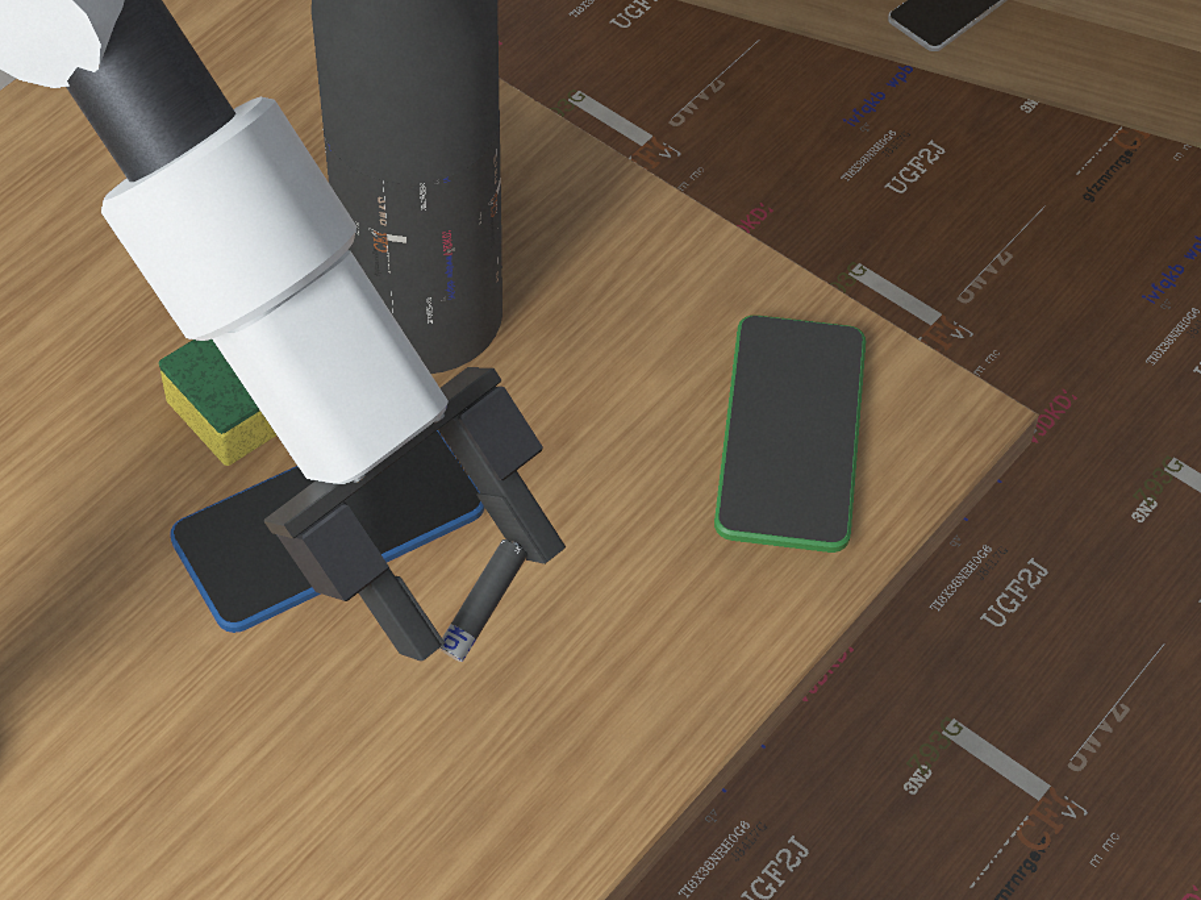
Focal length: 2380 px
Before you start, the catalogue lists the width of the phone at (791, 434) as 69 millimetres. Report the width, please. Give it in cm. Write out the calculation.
Real size ≈ 6.9 cm (given)
So the width is 6.9 cm.
